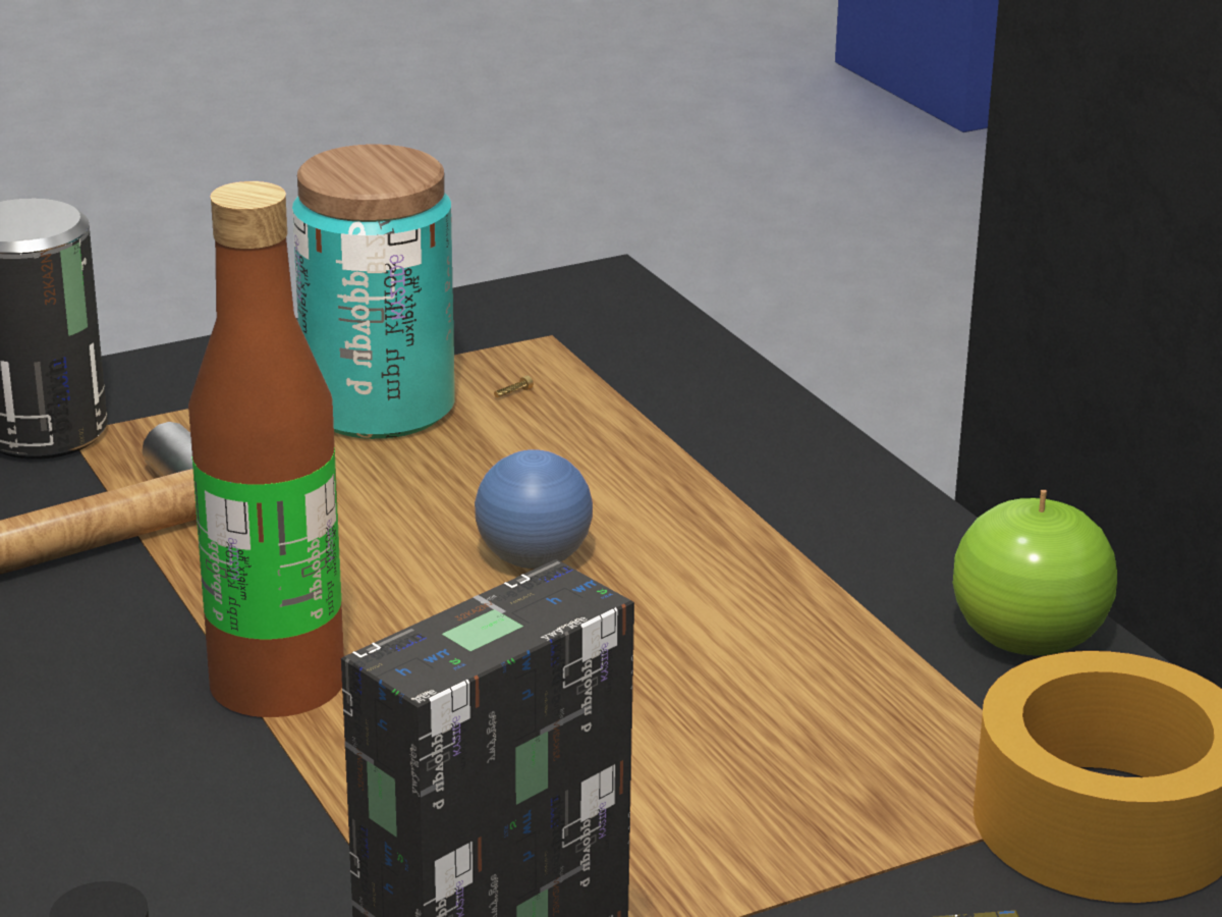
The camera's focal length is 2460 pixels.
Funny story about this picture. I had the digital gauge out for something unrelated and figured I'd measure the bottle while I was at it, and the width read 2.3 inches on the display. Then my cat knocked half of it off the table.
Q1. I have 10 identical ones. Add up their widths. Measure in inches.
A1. That would be 23 inches.

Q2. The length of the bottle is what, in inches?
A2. It's 9.2 inches long.

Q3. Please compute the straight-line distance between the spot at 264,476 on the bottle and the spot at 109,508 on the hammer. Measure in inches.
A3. Straight line: 7.8 inches.

